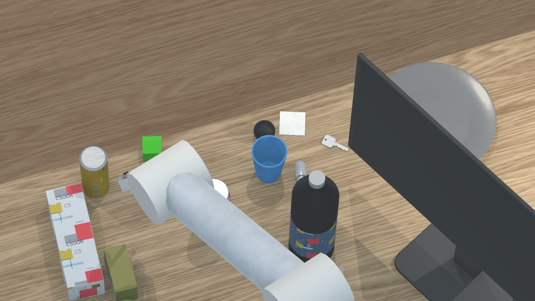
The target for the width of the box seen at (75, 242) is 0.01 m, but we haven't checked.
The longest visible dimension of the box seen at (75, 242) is 0.22 m.
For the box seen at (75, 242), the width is 0.07 m.
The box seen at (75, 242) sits 5.34 m from the camera.
